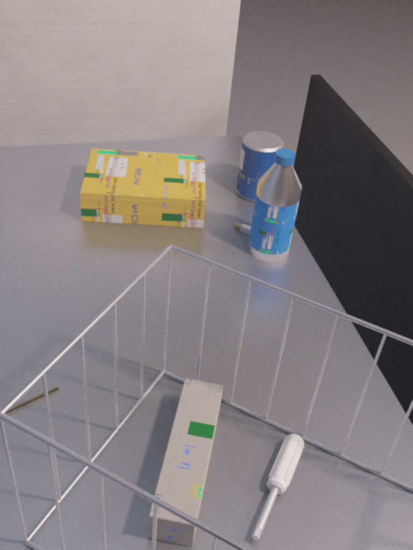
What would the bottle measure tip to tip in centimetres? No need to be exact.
Roughly 19cm.
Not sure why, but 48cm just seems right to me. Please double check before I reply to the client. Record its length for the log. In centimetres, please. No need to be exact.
My estimate is 19cm.
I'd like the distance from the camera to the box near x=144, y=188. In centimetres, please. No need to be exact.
Its depth is about 106cm.
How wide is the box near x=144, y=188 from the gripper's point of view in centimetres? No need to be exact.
roughly 21cm
